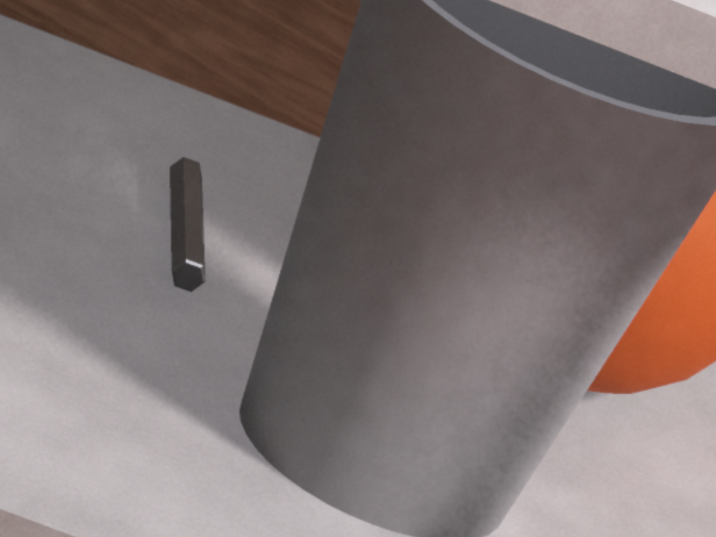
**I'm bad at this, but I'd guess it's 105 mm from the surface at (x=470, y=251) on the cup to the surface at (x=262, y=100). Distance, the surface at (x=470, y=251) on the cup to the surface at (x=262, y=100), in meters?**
2.777

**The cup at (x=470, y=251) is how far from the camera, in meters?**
0.95

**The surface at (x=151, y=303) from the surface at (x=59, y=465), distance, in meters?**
0.089

